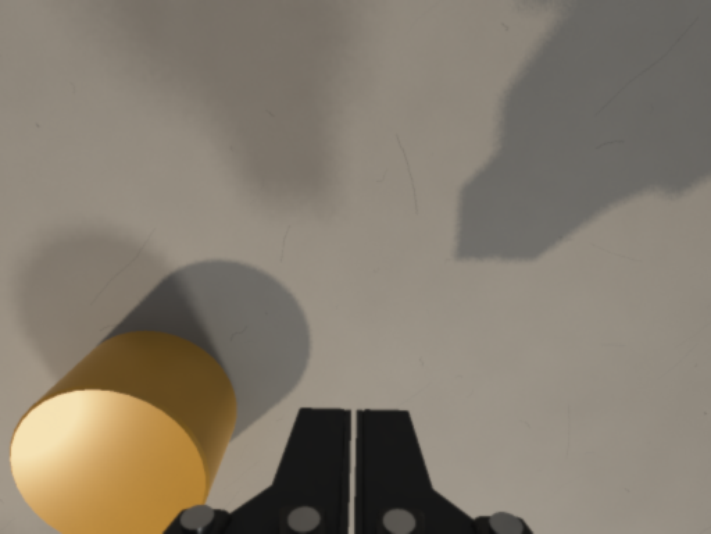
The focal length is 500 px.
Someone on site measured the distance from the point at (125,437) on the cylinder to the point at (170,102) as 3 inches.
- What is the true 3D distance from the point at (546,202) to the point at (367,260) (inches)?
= 2
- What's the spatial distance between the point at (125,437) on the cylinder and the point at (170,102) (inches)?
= 3
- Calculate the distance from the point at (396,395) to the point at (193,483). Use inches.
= 2
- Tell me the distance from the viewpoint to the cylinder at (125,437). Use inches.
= 4
